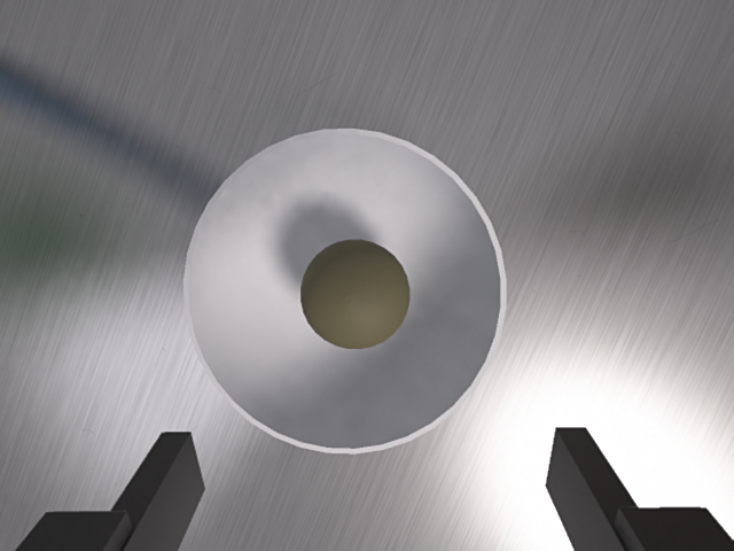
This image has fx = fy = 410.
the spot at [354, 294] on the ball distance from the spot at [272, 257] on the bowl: 9 centimeters
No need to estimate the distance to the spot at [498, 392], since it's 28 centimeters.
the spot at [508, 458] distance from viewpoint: 28 centimeters
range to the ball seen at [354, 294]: 21 centimeters
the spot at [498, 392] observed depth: 28 centimeters
